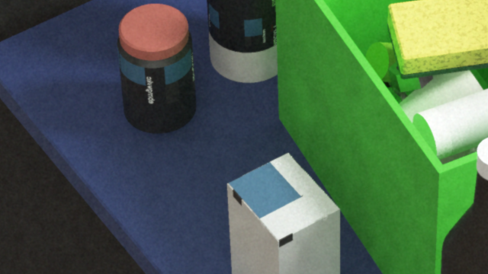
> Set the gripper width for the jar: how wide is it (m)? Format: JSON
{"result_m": 0.07}
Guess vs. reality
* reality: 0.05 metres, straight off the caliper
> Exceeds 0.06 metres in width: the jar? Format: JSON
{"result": false}
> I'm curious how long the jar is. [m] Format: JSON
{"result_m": 0.09}
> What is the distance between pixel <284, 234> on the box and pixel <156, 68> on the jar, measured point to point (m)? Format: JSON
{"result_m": 0.2}
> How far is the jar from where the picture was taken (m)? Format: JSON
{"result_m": 1.5}
